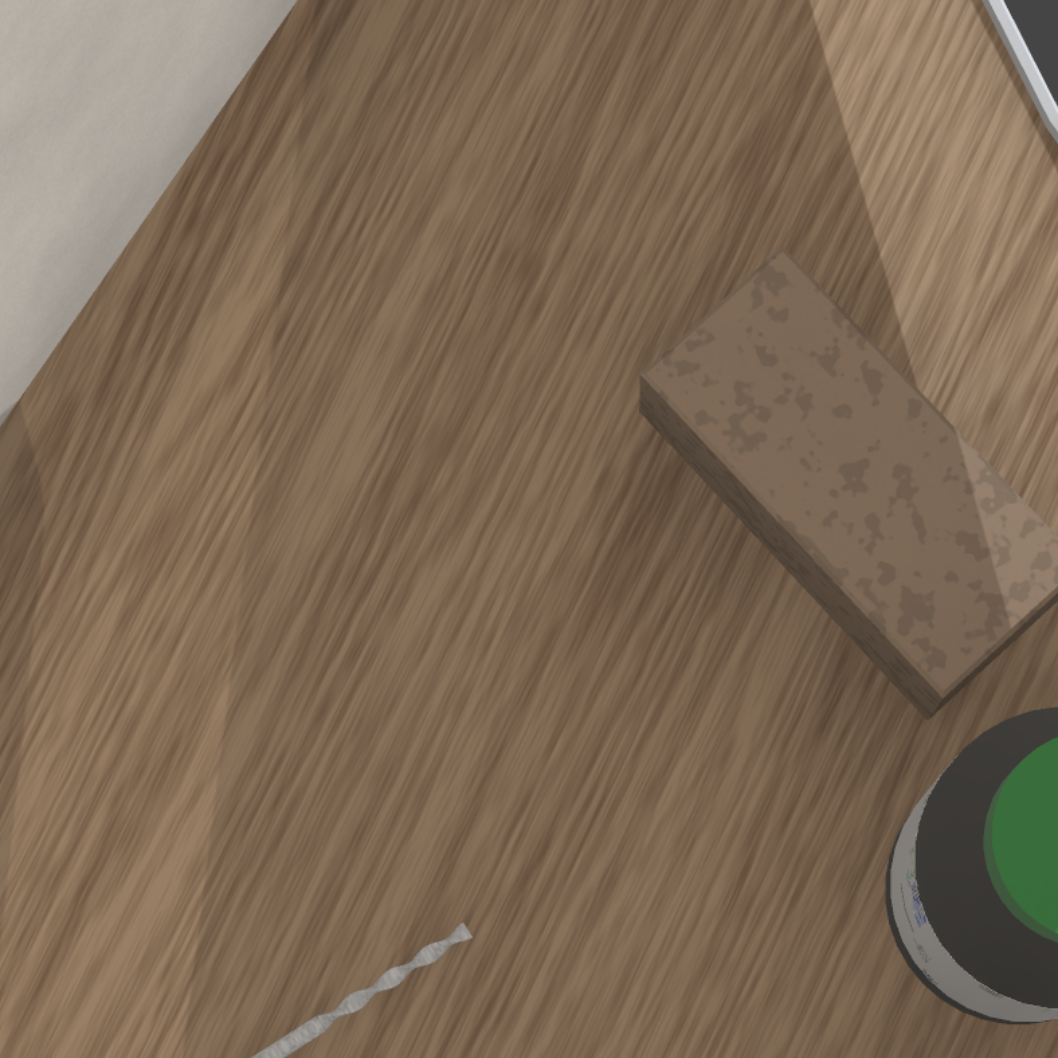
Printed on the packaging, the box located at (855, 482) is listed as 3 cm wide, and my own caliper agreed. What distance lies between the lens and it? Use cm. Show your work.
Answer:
True size = 3.0 cm (your figure)
Edges: (774, 557), (934, 407)
Size in pixels = sqrt((934 - 774)^2 + (557 - 407)^2) = 219 px
Focal length ≈ 3850 px
Distance from the camera = focal length * true size / size in pixels = 3850 * 3.0 / 219 = 52.7 cm
